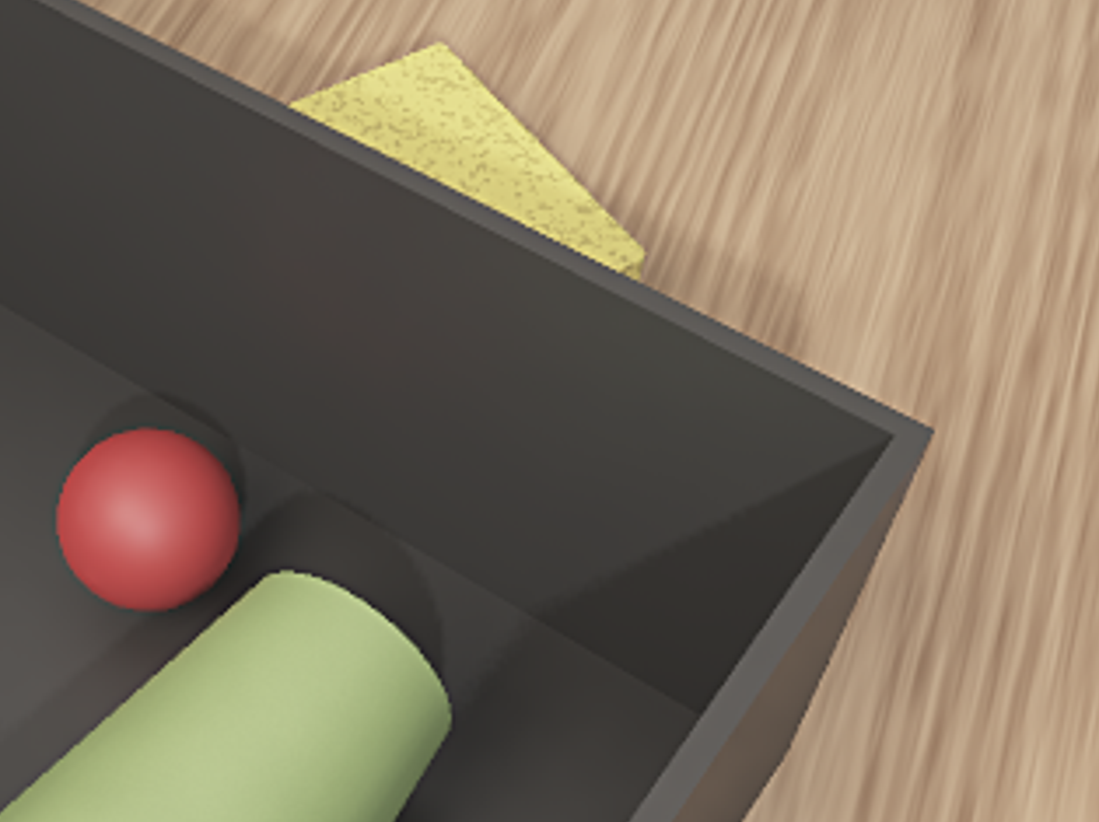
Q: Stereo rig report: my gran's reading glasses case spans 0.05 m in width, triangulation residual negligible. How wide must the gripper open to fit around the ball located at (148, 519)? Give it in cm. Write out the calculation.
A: Distance from the camera: about 41.4 cm
Endpoints: (86, 583), (212, 457)
Span in the image = sqrt((212 - 86)^2 + (583 - 457)^2) = 178 px
Focal length: about 1810 px
Real span = distance from the camera * span in the image / focal length = 41.4 * 178 / 1810 = 4.1 cm
